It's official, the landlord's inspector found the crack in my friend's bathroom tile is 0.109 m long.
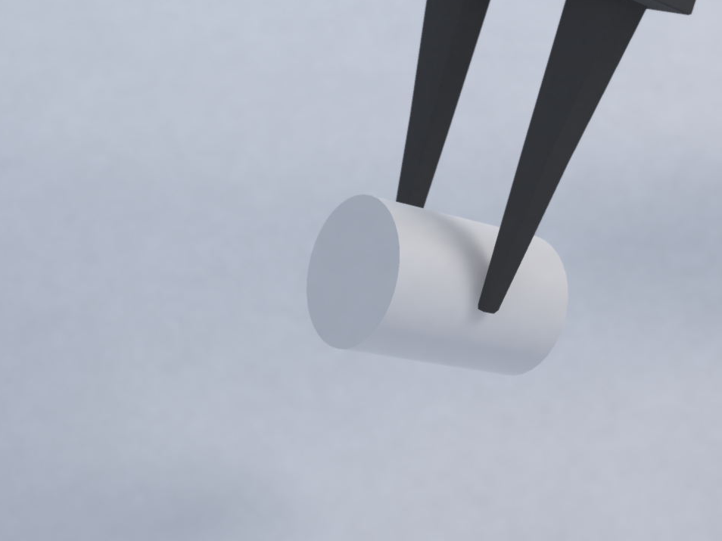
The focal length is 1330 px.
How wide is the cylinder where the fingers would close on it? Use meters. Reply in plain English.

Close to 0.046 m.

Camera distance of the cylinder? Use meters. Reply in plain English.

The cylinder sits about 0.391 m away.

